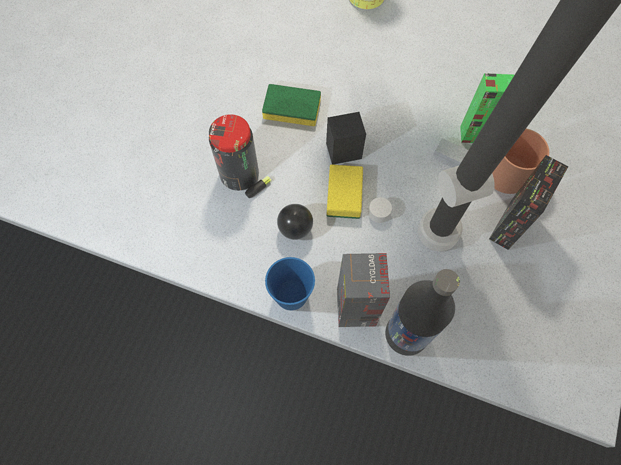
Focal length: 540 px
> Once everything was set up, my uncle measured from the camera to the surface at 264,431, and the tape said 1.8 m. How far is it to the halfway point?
0.9 m
